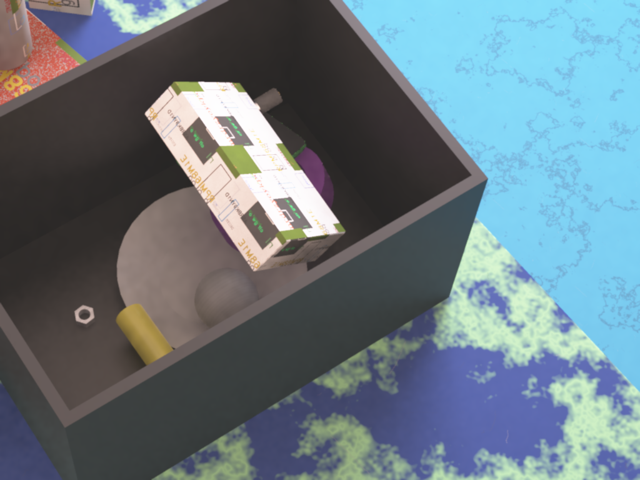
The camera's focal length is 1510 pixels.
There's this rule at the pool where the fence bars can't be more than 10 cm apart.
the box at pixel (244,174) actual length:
17.8 cm.
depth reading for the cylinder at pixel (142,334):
129 cm.
